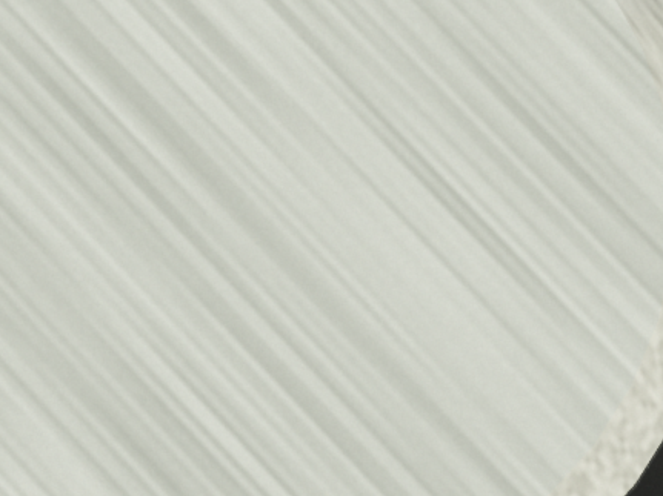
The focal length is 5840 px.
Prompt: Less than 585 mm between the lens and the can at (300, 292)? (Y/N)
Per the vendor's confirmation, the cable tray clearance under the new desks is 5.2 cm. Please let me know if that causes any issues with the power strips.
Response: Y

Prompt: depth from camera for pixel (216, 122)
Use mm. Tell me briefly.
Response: The camera is separated from pixel (216, 122) by 475 mm.

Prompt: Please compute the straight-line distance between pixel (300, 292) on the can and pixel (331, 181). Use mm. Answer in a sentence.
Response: The straight-line distance between pixel (300, 292) on the can and pixel (331, 181) is 9 mm.

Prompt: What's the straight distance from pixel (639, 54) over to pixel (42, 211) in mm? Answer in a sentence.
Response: The direct distance between pixel (639, 54) and pixel (42, 211) works out to 50 mm.

